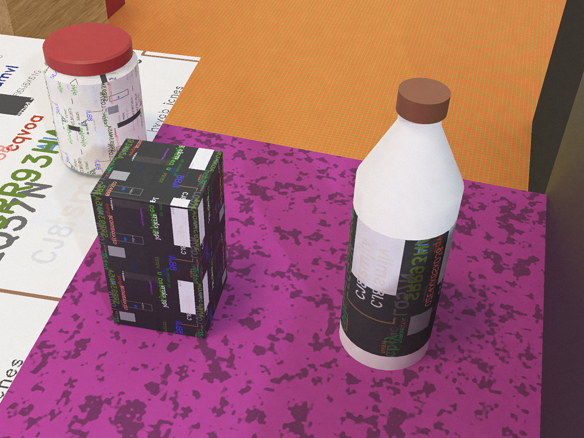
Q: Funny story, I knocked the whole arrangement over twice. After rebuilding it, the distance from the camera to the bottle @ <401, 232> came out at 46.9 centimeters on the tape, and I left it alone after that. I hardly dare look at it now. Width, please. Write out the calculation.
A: Distance ≈ 46.9 cm, as given
Endpoints: (352, 212), (453, 234)
Apparent span = √((453 − 352)² + (234 − 212)²) = 103 px
Focal length ≈ 740 px
Actual span = distance × apparent span / focal length = 46.9 × 103 / 740 = 6.5 cm
